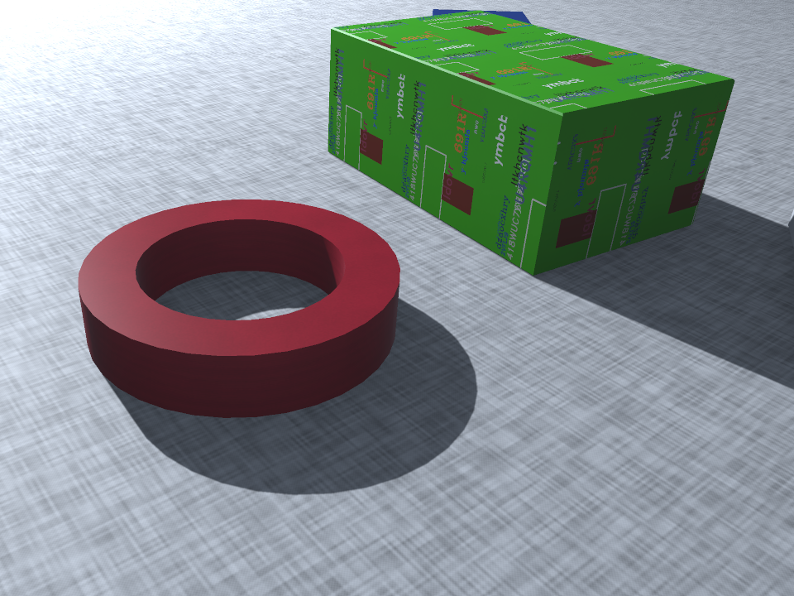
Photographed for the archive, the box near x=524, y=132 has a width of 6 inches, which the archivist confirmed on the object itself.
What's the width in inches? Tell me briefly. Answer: 6 inches wide.
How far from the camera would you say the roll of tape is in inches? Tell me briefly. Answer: 7.3 inches.
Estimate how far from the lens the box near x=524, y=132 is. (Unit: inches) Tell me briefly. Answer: That's 9.6 inches.
